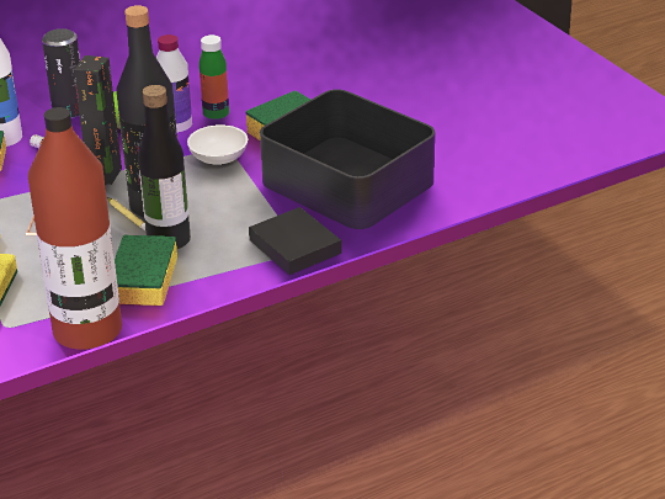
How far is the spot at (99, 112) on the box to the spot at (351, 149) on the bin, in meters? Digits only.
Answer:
0.38
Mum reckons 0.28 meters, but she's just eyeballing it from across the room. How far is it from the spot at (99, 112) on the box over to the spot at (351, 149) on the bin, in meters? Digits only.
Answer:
0.38
